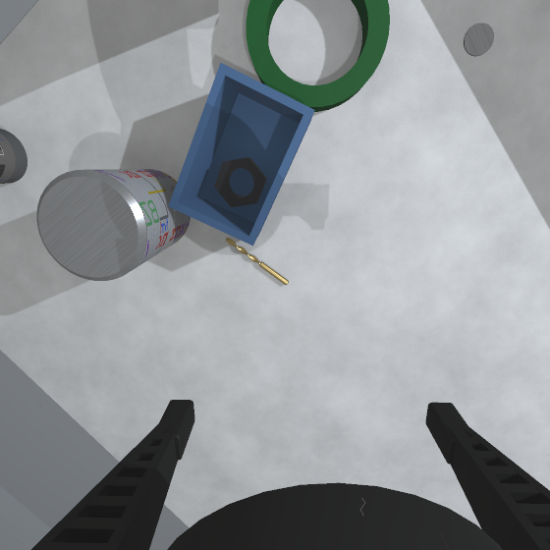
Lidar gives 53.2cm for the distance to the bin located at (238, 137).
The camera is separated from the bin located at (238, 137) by 53.2cm.
